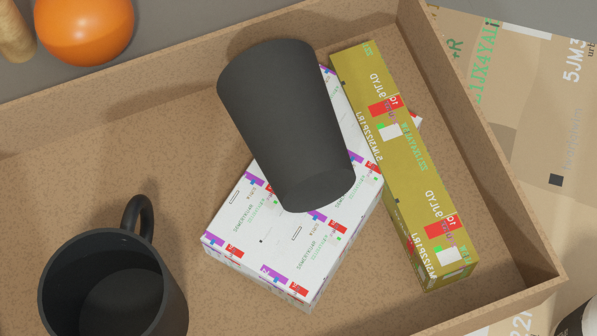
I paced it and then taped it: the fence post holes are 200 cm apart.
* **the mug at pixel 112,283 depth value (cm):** 62.6
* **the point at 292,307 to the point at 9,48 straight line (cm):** 30.6
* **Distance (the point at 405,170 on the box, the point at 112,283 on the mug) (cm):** 22.9
